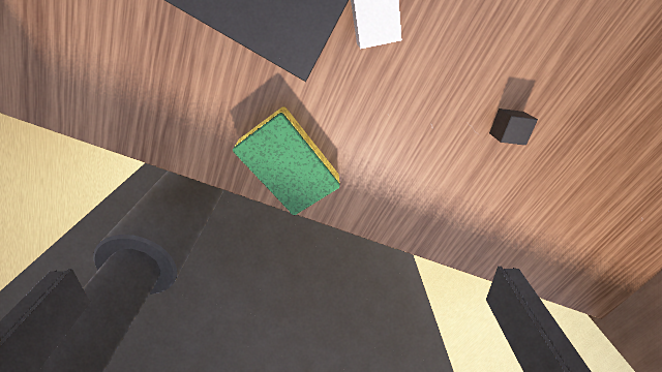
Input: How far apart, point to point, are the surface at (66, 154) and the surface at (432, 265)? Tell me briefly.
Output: 131.6 centimeters
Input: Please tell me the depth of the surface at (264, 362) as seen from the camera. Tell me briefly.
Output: The surface at (264, 362) sits about 54.3 centimeters away.
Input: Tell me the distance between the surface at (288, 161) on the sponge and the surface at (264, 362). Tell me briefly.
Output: The distance is about 40.7 centimeters.
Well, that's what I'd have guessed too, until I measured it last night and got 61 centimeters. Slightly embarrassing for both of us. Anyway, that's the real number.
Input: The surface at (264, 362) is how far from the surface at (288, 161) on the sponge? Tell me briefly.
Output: 61 centimeters
